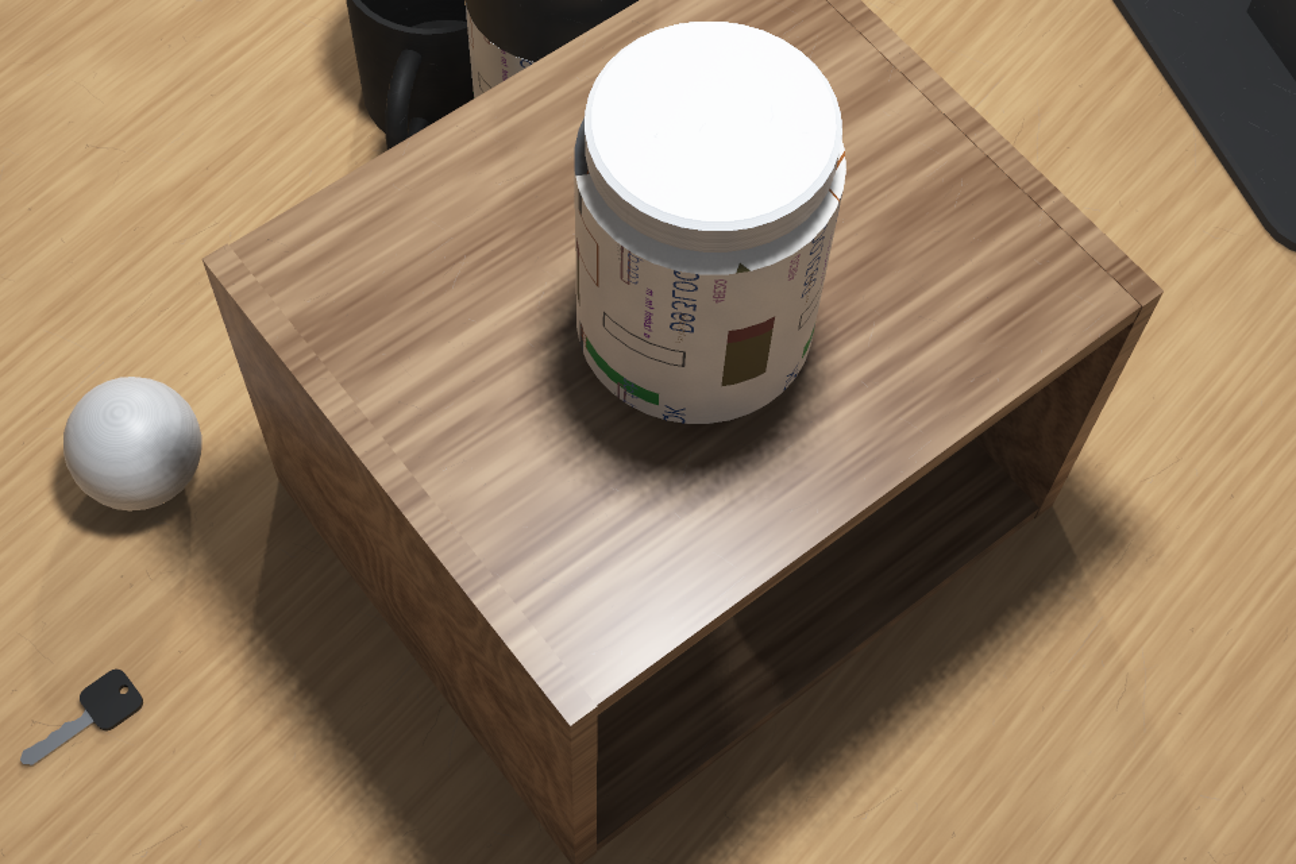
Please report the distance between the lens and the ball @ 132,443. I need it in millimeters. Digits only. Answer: 763
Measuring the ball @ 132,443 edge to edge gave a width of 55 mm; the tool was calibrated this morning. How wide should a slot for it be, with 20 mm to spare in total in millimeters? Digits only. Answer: 75
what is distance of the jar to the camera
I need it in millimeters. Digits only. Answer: 529
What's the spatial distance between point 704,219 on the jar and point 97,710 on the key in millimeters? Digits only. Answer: 382
